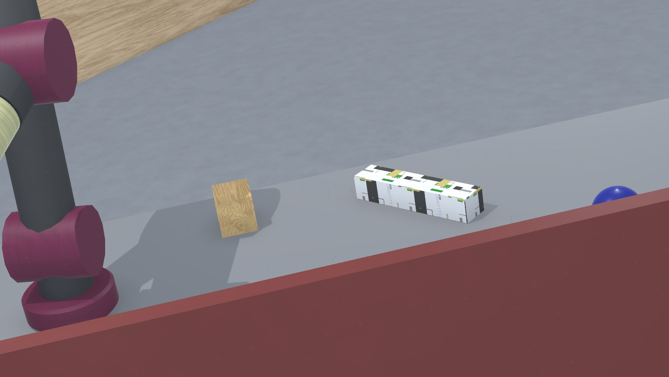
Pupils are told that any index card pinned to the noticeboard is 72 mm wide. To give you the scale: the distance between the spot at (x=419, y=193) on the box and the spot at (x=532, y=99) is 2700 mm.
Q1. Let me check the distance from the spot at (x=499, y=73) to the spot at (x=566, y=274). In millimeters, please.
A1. Straight line: 3771 mm.

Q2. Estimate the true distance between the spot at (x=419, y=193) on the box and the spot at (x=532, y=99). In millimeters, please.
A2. I get 2700 mm.

